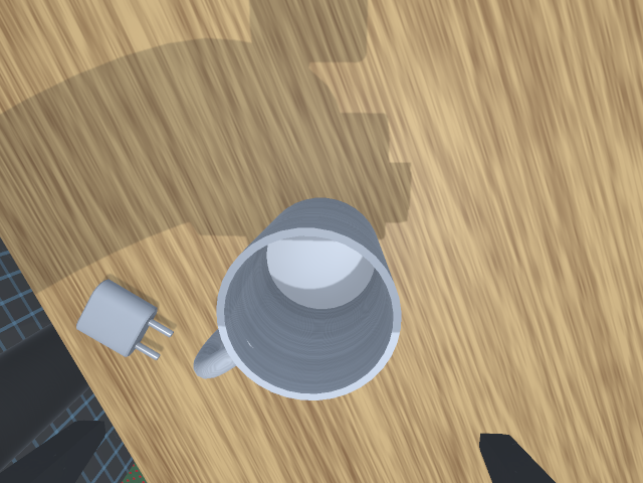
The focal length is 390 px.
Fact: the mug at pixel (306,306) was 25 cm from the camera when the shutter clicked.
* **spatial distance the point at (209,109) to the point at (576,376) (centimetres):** 29
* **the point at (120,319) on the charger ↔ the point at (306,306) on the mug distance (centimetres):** 12
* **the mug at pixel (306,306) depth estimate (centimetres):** 25
